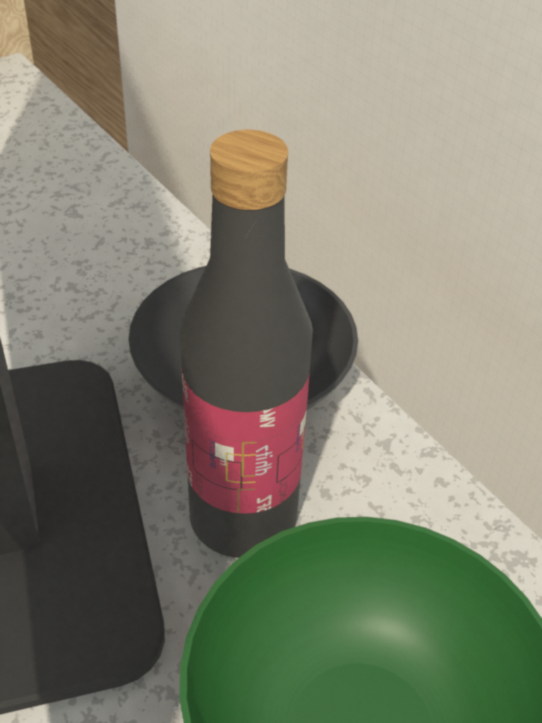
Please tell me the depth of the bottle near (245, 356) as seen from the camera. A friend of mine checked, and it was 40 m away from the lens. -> Roughly 40.2 centimeters. The 40 m figure must have the wrong number or unit.
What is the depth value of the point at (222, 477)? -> ~45.8 centimeters.
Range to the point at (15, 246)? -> ~68.7 centimeters.
